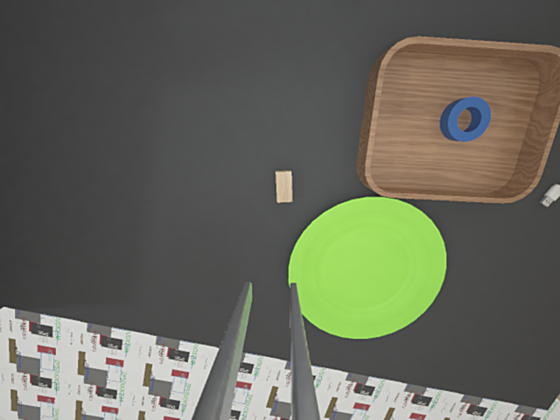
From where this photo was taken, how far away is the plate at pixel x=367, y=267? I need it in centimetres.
Approximately 43.1 cm
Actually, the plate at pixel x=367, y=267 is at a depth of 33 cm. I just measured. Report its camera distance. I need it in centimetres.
33 cm
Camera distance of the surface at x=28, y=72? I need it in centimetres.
Approximately 26.7 cm
